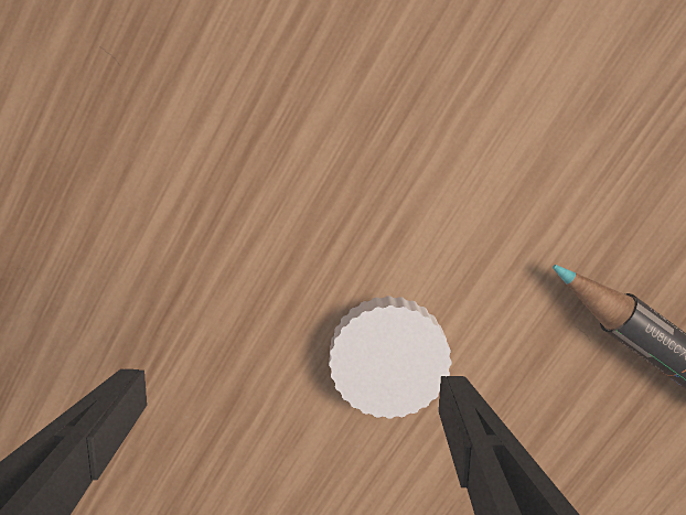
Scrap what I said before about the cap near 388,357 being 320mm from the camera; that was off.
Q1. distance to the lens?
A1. Somewhere near 231mm.

